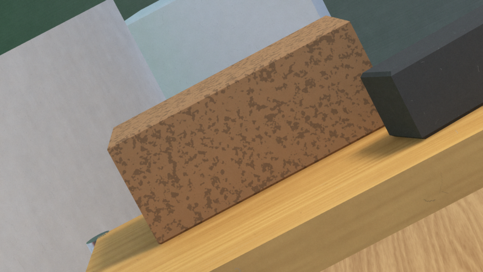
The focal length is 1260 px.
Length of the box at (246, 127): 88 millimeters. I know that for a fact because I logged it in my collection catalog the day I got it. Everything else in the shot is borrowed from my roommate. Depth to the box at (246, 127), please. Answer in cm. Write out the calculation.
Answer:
True size ≈ 8.8 cm (as stated)
Edge pixels: (129, 190), (370, 62)
Size in pixels = √((370 - 129)² + (190 - 62)²) = 273 px
Distance from the camera = focal length × true size / size in pixels = 1260 × 8.8 / 273 = 40.6 cm
